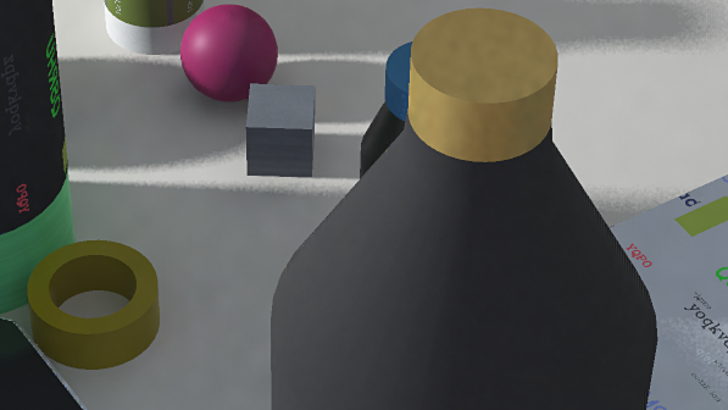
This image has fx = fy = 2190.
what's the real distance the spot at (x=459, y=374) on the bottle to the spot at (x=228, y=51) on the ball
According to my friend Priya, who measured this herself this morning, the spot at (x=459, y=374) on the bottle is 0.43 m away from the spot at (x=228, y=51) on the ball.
0.43 m
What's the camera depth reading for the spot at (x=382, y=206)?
roughly 0.465 m
